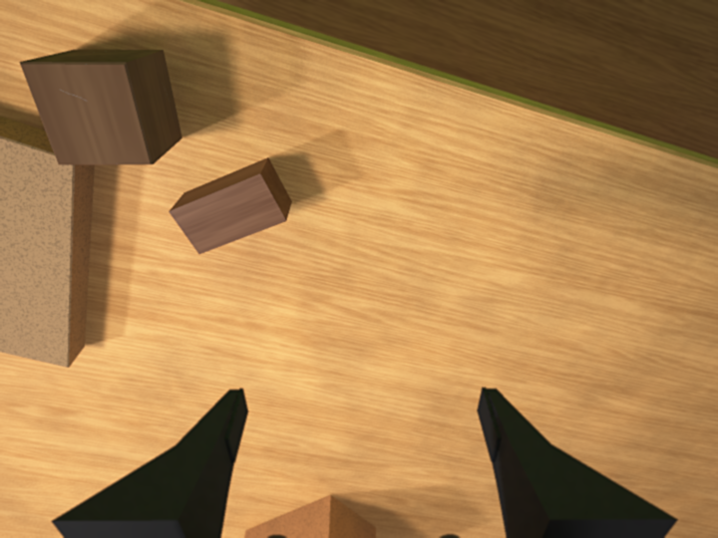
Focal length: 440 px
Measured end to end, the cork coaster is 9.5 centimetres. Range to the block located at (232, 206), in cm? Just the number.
23
